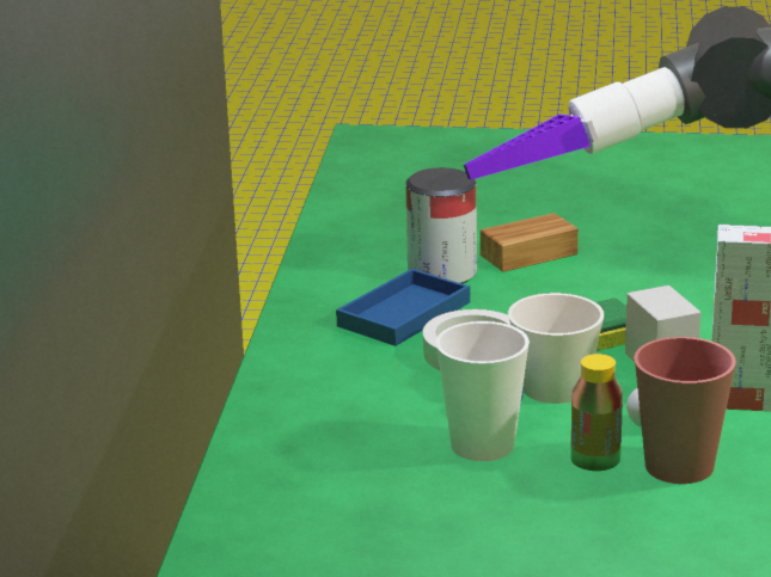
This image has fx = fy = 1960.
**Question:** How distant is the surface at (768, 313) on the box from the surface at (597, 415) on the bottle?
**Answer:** 0.2m

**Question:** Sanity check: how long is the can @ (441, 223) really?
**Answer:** 0.11m

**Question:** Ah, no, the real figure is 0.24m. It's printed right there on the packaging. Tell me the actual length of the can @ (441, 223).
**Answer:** 0.24m

